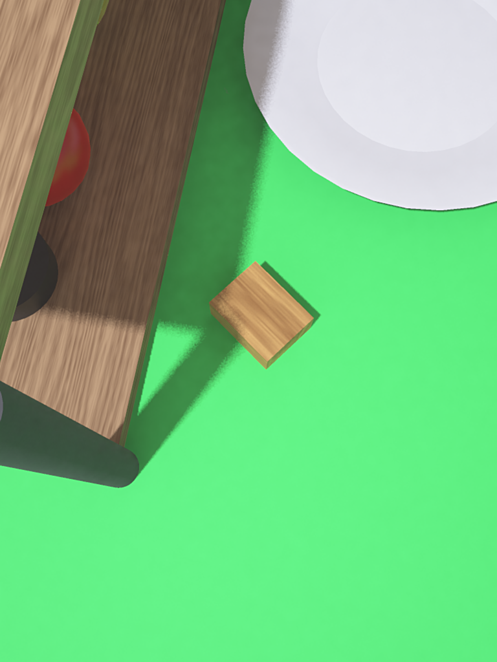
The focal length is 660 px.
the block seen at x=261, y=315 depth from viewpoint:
365 mm
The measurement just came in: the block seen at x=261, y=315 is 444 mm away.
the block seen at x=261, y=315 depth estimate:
444 mm
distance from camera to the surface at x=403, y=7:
535 mm
